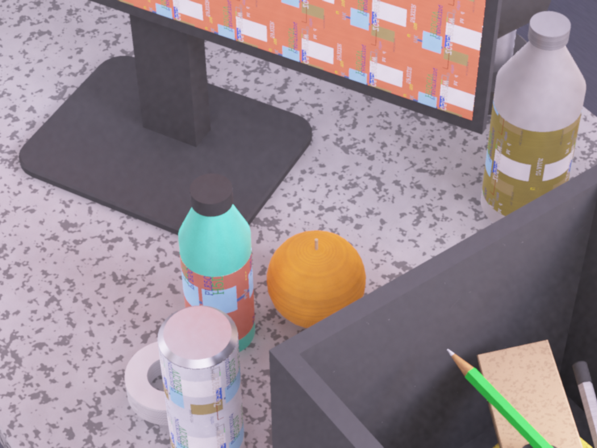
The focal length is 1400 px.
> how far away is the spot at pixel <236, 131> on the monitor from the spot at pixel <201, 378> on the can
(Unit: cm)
37
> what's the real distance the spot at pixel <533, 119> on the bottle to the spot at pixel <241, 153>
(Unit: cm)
27
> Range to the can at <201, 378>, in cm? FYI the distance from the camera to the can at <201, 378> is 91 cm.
91
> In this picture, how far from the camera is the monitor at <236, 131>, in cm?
123
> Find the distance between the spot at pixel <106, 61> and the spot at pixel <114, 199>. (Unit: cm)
18
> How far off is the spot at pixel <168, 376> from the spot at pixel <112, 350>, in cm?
16
